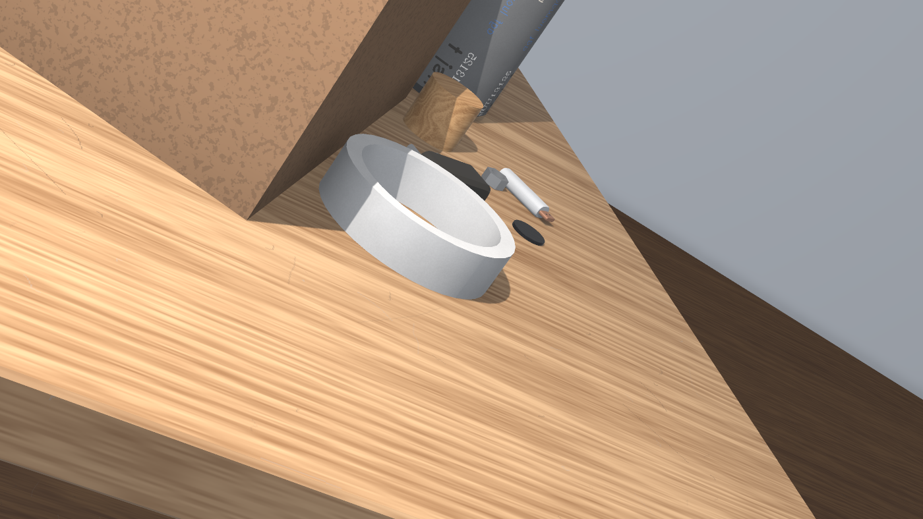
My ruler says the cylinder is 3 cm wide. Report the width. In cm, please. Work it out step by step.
True span: about 3.0 cm (your figure)
Answer: 3.0 cm
